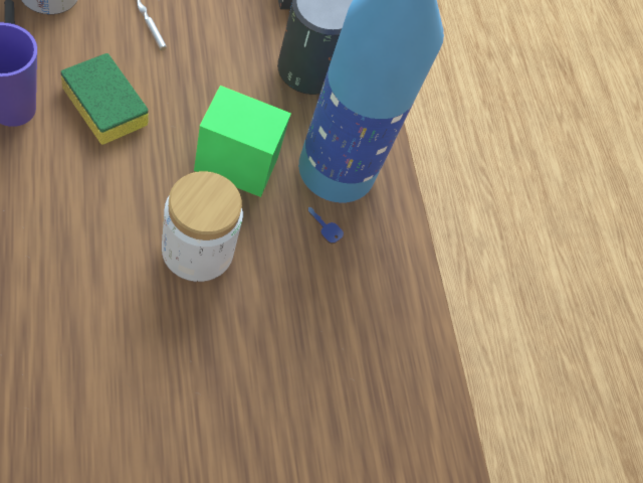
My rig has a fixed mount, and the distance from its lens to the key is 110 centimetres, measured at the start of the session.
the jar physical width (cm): 8.6
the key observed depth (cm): 110
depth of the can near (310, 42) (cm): 110.6
